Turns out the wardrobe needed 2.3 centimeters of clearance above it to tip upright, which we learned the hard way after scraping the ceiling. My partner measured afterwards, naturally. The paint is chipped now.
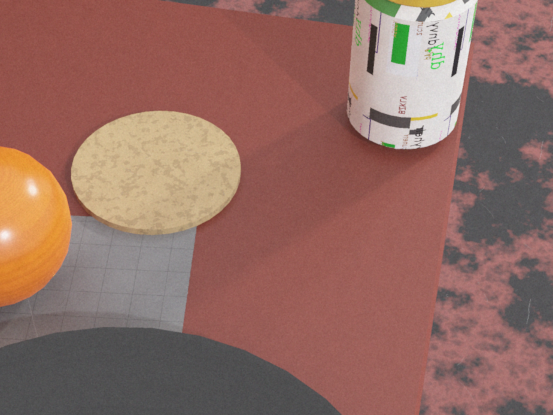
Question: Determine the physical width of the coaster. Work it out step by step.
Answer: Depth ≈ 60.6 cm
Edge pixels: (71, 172), (240, 172)
Span in pixels = 240 - 71 = 169 px
Focal length ≈ 1140 px
Physical span = depth × span in pixels / focal length = 60.6 × 169 / 1140 = 9.0 cm
